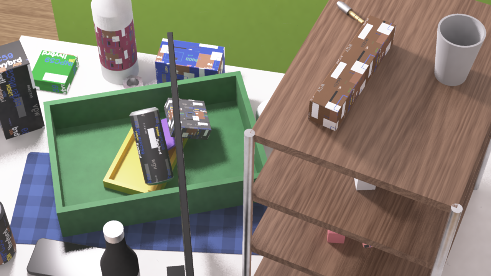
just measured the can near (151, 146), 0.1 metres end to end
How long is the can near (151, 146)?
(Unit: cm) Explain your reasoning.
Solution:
True size ≈ 10.0 cm (your figure)
There's nothing to calculate: the length is 10.0 cm.
